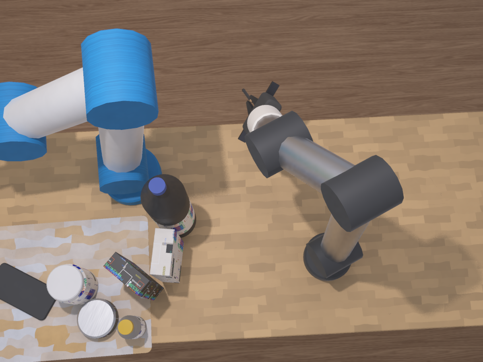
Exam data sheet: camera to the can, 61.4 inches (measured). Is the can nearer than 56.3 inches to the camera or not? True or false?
false
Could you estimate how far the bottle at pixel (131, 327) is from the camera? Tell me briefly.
The depth is 57.3 inches.
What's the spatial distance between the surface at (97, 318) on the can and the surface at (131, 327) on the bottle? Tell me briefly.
It comes to 6.2 inches.
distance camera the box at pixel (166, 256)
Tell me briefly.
56.2 inches from the camera.
